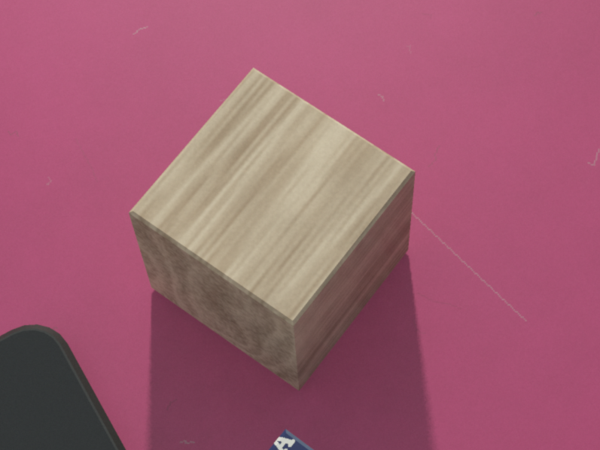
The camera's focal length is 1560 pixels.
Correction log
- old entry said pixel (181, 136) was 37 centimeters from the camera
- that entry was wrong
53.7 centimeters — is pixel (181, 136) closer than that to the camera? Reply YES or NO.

YES

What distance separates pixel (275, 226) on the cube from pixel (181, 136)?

Roughly 6.7 centimeters

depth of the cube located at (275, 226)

Roughly 32.8 centimeters

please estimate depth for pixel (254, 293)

Roughly 32.2 centimeters

